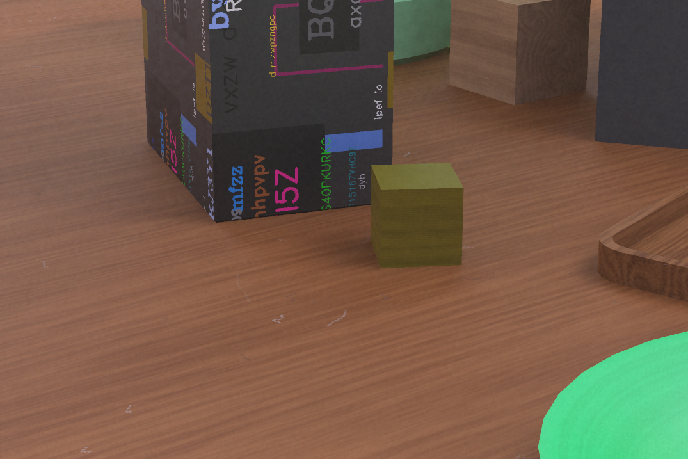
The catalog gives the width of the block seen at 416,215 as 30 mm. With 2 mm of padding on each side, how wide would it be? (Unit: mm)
It works out to 34 mm.
